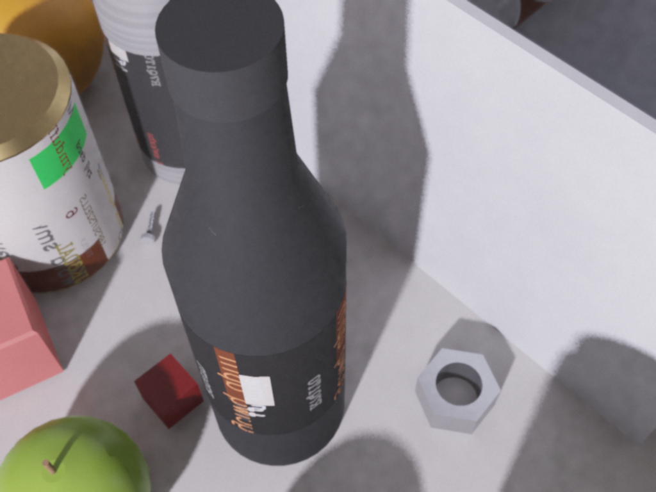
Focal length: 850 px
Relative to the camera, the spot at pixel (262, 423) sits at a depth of 13 inches.
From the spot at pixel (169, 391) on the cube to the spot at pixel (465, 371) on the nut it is 5.3 inches.
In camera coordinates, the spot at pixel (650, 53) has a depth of 19.8 inches.
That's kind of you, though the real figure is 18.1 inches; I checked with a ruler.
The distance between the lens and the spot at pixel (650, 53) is 18.1 inches.
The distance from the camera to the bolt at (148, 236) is 15.6 inches.
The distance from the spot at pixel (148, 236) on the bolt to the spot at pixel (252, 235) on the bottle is 7.5 inches.
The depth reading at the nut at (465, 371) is 14 inches.
